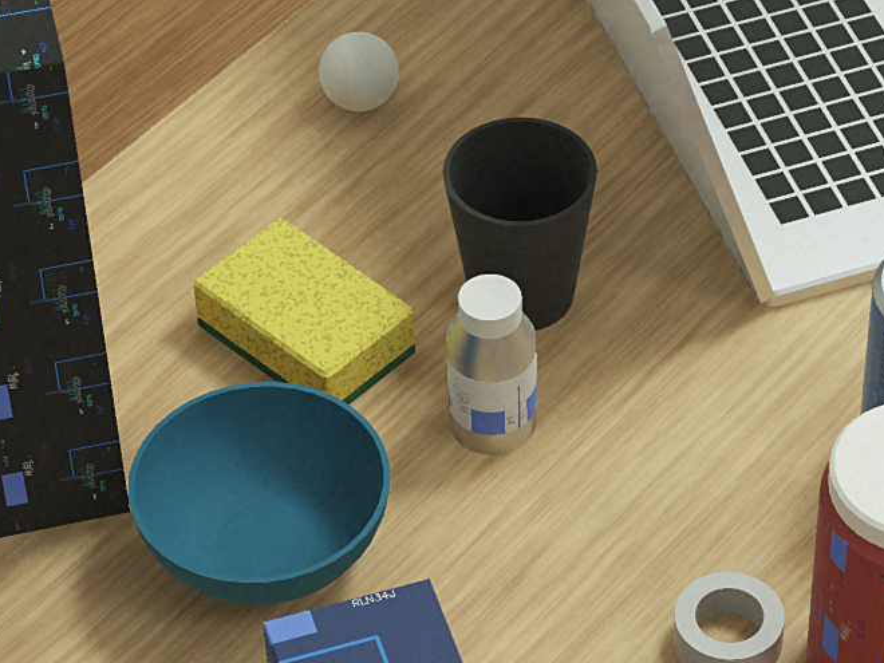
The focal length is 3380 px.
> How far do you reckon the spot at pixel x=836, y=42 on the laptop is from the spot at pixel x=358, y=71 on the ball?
26 centimeters.
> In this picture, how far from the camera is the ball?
179 centimeters.
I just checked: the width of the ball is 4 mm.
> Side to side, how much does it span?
Roughly 4 centimeters. The 4 mm figure must have the wrong number or unit.
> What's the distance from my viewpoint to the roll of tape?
158 centimeters.
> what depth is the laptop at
184 centimeters.
